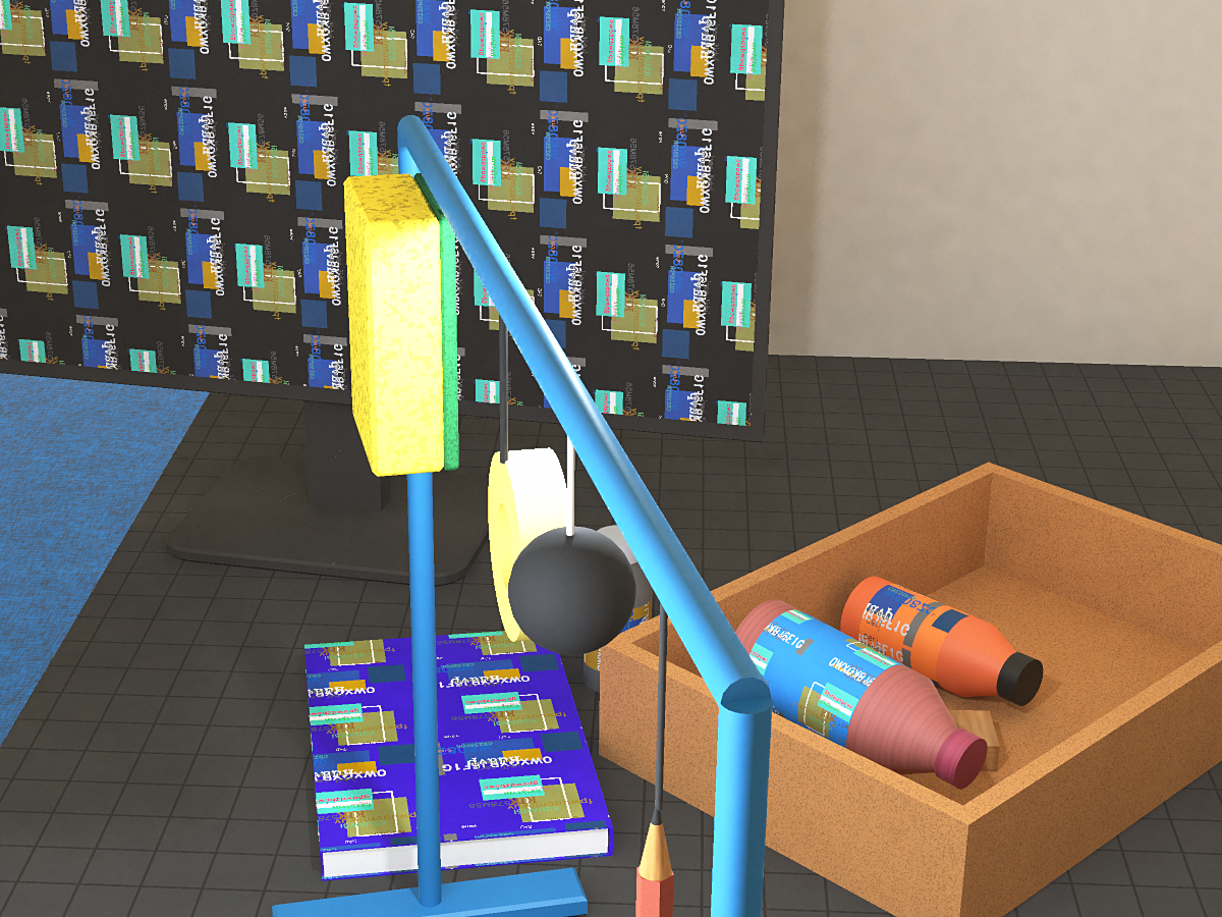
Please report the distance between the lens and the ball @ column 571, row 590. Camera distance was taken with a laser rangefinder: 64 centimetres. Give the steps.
Depth = 64.0 cm (given)
Answer: 64.0 cm
